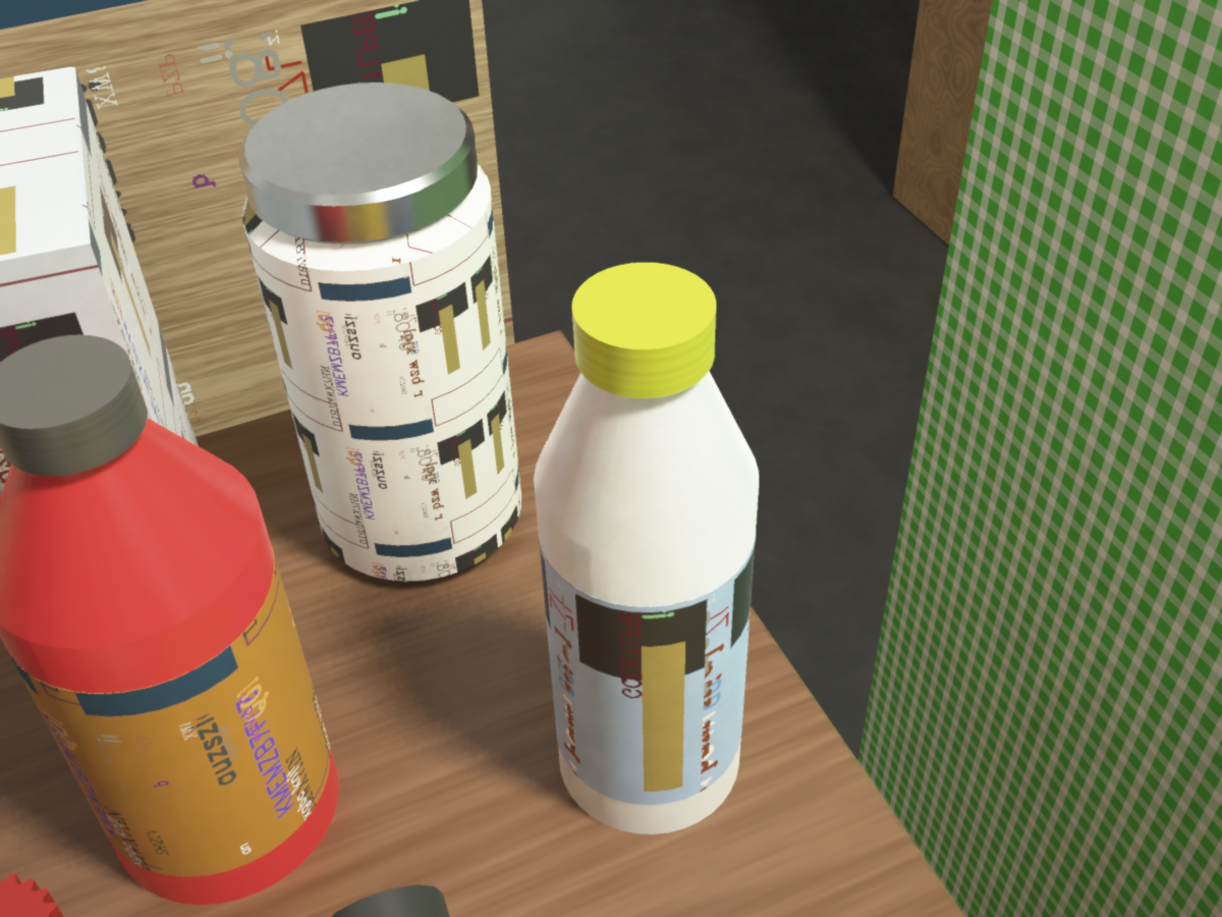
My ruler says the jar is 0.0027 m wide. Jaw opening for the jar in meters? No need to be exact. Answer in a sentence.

That 0.0027 m doesn't fit this picture. I'd estimate 0.07 m.

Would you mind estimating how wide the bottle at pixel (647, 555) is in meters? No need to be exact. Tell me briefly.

Approximately 0.05 m.

